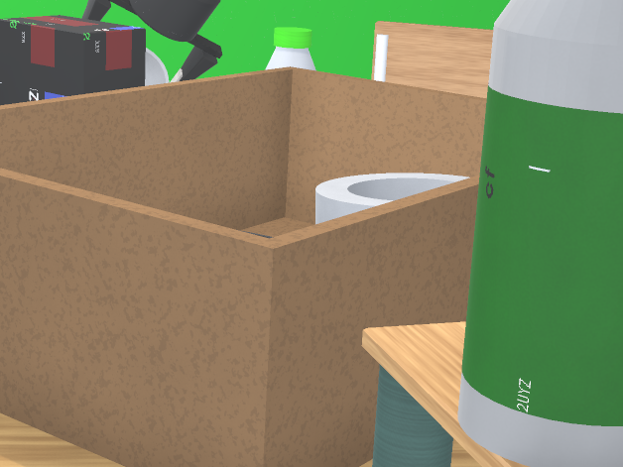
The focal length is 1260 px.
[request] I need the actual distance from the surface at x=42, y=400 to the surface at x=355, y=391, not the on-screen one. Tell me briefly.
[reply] About 15.1 centimeters.
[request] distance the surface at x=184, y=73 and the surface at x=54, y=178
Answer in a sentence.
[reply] It's about 40.8 centimeters.
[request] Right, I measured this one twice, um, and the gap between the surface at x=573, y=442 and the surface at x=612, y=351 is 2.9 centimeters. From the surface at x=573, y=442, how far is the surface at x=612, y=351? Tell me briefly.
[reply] Based on your figure, 2.9 centimeters.
